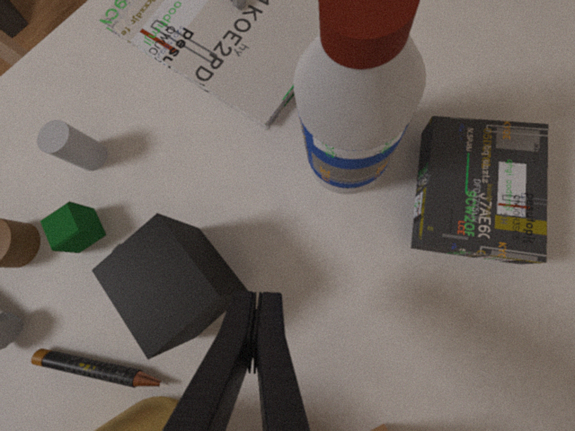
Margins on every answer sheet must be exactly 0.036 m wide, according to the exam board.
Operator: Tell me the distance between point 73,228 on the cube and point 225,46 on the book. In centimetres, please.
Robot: 17.5 cm
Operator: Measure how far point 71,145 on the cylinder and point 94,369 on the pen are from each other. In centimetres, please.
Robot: 15.3 cm
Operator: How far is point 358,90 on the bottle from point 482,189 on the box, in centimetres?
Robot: 11 cm
